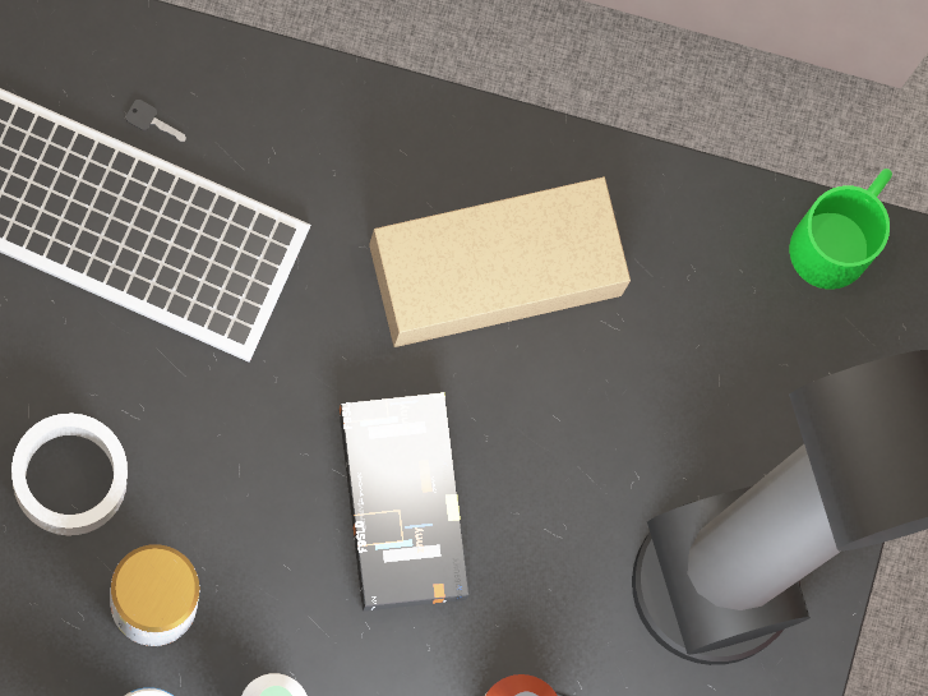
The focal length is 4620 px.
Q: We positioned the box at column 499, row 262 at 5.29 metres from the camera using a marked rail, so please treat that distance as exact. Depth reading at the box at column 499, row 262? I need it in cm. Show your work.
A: Distance from the camera = 529.0 cm (as stated)
No estimate is needed, so the answer is 529.0 cm.
